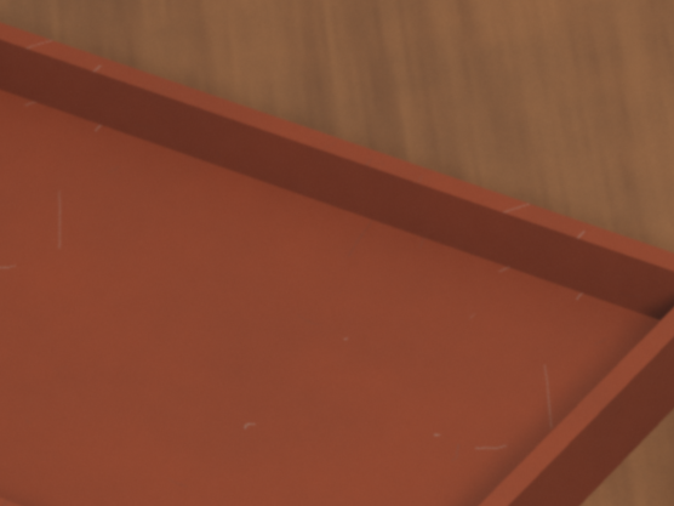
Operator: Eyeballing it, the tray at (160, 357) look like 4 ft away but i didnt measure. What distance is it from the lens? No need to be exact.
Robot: Approx. 5 ft.
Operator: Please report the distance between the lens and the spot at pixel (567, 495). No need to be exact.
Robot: Approx. 4 ft.
